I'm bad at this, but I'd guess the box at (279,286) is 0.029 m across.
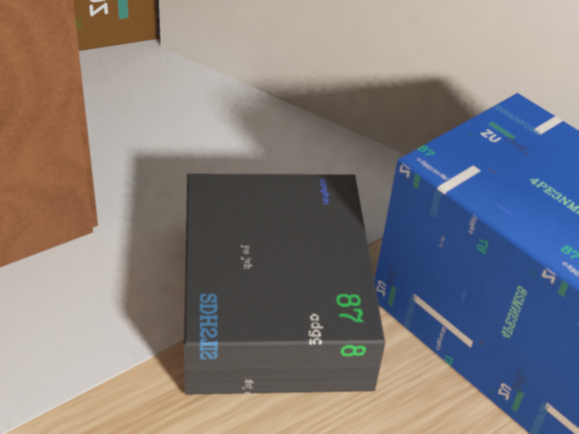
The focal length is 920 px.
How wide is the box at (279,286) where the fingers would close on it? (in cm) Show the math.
Depth ≈ 33.6 cm
Opposite edges: (185, 284), (374, 284)
Apparent size = 374 − 185 = 189 px
True size = depth × apparent size ÷ focal length = 33.6 × 189 ÷ 920 = 6.9 cm
